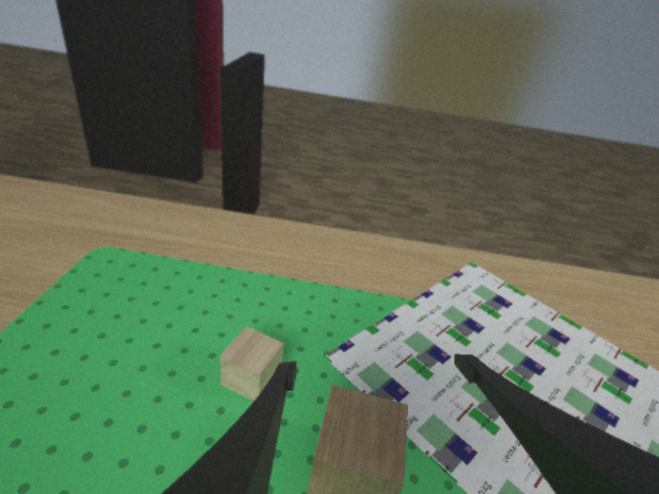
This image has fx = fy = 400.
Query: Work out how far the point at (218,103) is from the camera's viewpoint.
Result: about 256.6 centimetres
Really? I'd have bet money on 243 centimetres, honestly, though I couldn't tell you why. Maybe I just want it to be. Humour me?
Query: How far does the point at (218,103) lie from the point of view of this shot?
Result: about 256.6 centimetres
